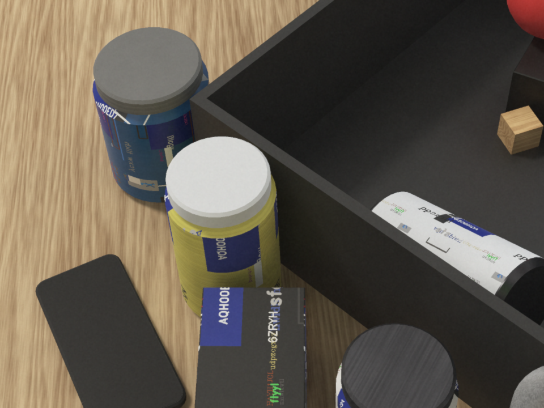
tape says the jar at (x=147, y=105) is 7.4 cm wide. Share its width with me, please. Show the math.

Physical size = 7.4 cm (as stated)
There's nothing to calculate: the width is 7.4 cm.
